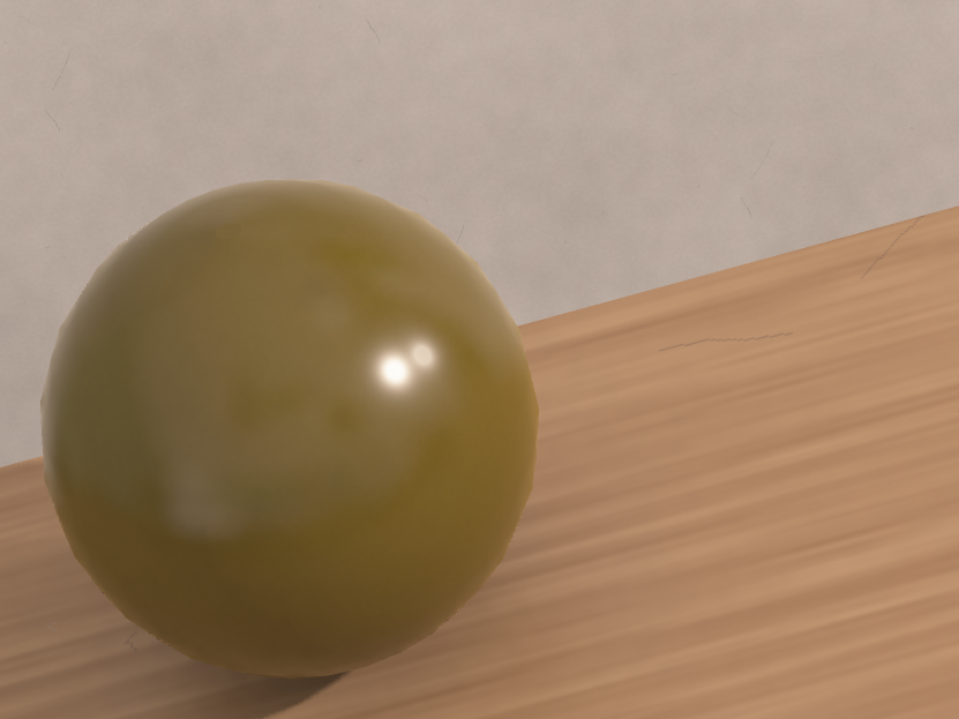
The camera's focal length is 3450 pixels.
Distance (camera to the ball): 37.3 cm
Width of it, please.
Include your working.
Distance from the camera ≈ 37.3 cm (given)
Opposite edges: (42, 428), (537, 428)
Size in the image = 537 - 42 = 495 px
True size = distance from the camera · size in the image / focal length = 37.3 · 495 / 3450 = 5.4 cm
